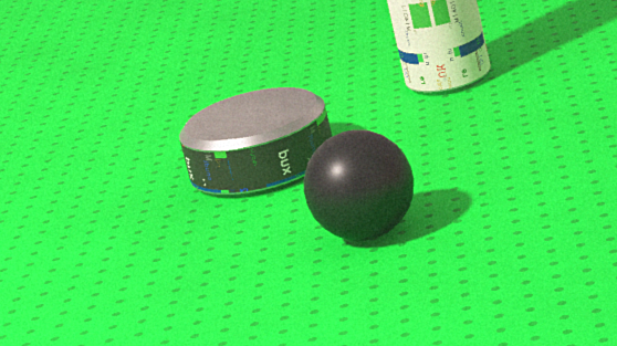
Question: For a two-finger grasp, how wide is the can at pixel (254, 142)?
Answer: My estimate is 83 millimeters.

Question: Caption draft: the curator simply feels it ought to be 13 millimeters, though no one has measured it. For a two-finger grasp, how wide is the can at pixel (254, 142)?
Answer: Around 83 millimeters across.

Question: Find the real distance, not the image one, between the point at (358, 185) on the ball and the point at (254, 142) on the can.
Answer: approx 127 millimeters

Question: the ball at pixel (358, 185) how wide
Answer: I'd estimate 55 millimeters.

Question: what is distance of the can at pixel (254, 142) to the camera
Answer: Its depth is about 1148 millimeters.

